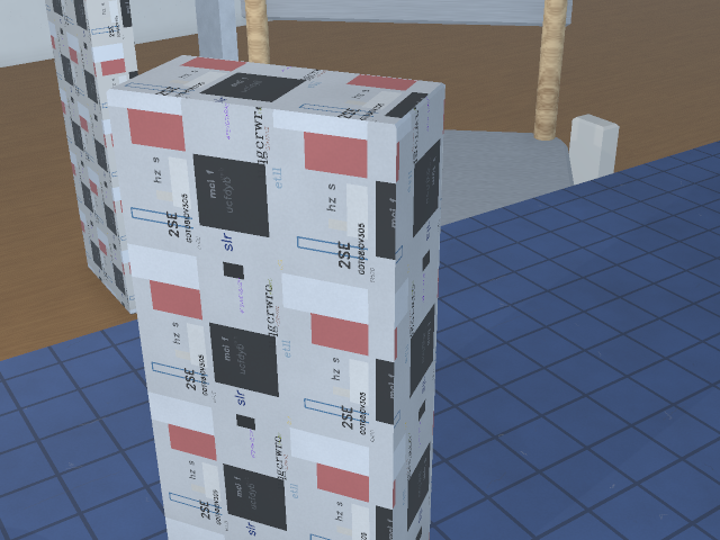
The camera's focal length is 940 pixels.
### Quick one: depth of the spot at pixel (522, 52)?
336.9 centimetres

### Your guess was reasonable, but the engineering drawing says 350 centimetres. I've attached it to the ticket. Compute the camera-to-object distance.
350 centimetres

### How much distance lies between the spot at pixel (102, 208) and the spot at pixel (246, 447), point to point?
153.4 centimetres

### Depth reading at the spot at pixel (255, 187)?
26.7 centimetres

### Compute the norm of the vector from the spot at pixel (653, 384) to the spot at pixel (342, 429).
23.8 centimetres

